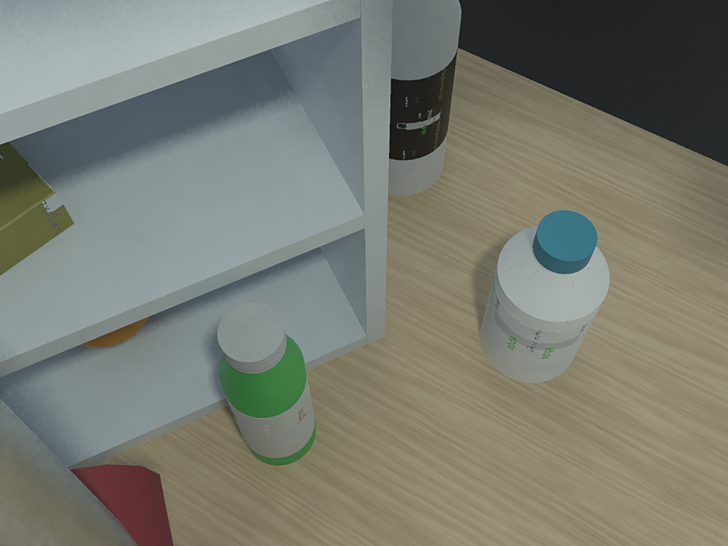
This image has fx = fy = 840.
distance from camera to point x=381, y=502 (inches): 18.7
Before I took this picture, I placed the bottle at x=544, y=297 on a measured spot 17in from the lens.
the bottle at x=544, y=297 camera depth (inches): 17
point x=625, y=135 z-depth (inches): 23.7
